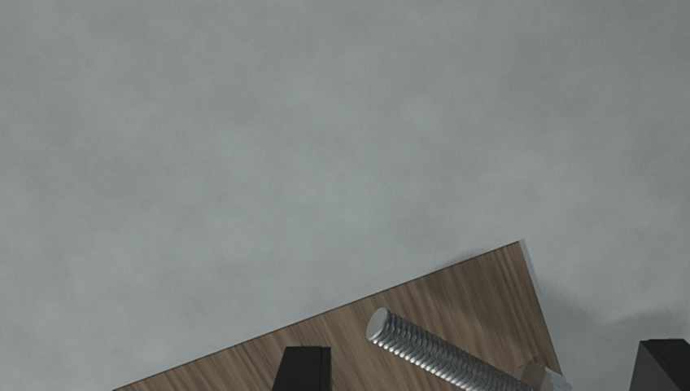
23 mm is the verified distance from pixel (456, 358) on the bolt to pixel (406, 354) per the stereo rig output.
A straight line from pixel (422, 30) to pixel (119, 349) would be 202 mm long.
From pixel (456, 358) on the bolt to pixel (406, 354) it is 23 mm.
